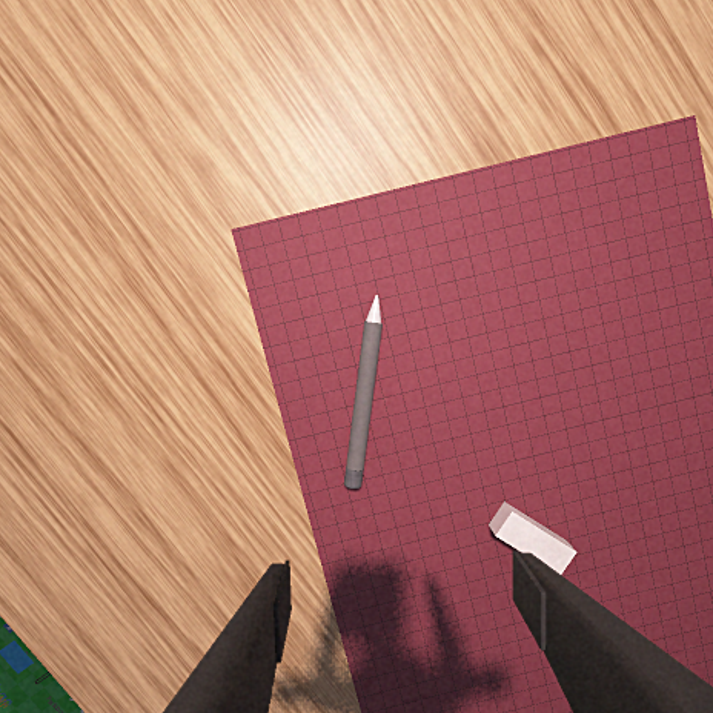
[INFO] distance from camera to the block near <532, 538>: 356 mm
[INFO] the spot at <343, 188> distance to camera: 346 mm
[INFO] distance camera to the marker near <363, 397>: 348 mm
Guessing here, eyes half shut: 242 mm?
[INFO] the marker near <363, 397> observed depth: 348 mm
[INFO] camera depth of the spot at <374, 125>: 341 mm
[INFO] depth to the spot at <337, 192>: 346 mm
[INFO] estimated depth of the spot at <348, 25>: 334 mm
